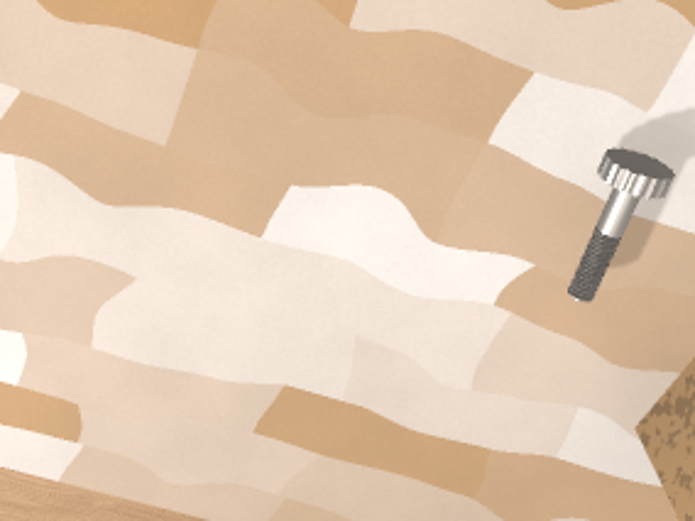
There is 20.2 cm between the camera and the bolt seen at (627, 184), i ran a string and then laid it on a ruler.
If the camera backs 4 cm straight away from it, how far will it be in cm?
That comes to 24.2 cm.
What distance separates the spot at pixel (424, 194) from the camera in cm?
The depth is 21.5 cm.
